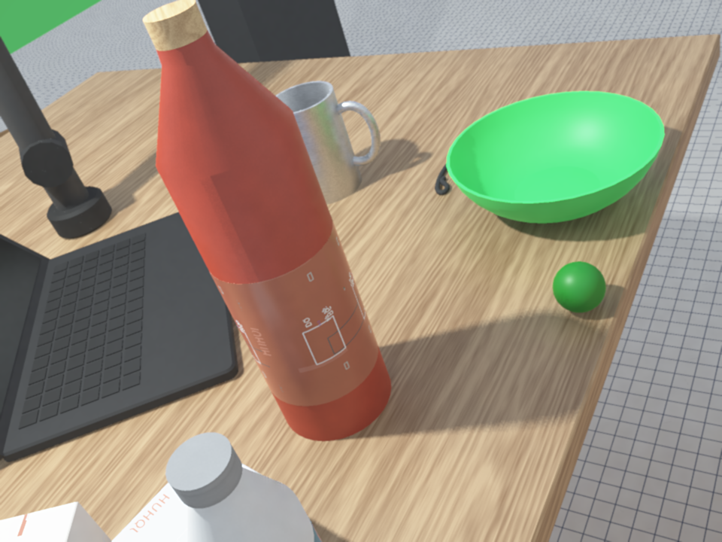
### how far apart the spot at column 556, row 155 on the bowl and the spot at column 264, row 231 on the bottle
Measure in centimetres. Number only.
41.6

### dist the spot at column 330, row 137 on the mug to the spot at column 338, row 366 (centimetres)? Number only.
33.7

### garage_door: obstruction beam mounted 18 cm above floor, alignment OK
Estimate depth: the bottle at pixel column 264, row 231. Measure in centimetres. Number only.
42.4

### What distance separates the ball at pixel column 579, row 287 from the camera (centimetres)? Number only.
54.1

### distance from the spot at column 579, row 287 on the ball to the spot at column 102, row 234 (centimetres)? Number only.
60.4

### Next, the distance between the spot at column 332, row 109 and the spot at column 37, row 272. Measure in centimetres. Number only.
38.5

